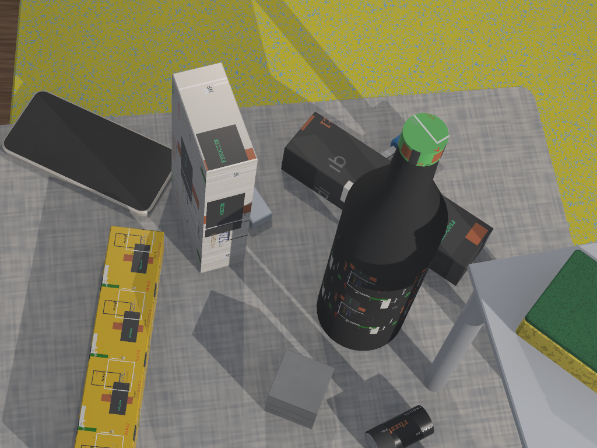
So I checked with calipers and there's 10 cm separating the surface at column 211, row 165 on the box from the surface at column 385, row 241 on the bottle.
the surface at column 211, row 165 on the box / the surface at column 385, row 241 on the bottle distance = 10 cm.
